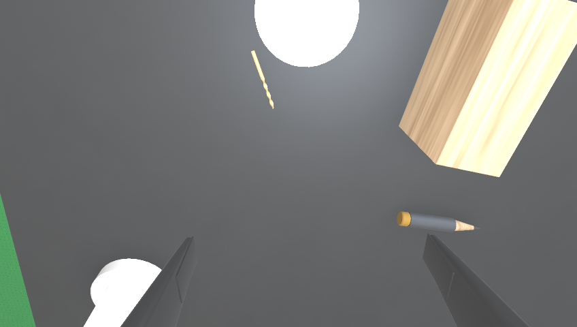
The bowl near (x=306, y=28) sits 279 millimetres from the camera.
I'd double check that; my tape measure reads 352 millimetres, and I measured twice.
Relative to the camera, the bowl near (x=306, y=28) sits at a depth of 352 millimetres.
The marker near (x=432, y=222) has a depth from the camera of 455 millimetres.
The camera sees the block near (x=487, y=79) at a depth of 278 millimetres.
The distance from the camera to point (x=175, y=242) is 479 millimetres.
